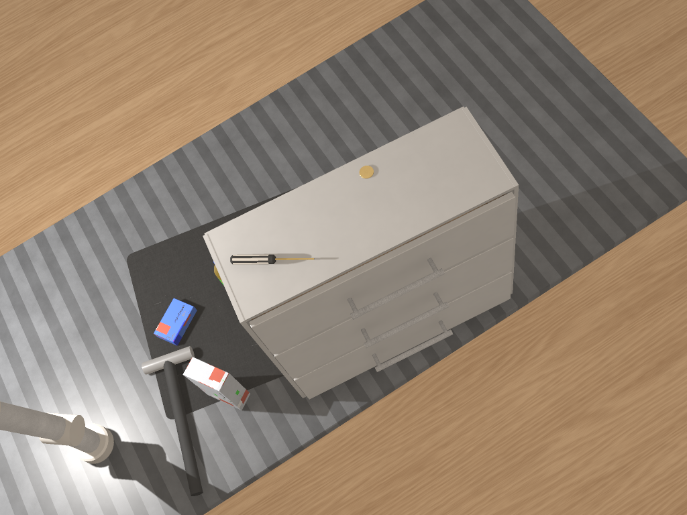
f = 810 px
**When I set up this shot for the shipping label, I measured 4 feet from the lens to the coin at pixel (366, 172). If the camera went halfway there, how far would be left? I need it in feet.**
2 feet.

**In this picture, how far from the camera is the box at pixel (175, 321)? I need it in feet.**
5.3 feet.

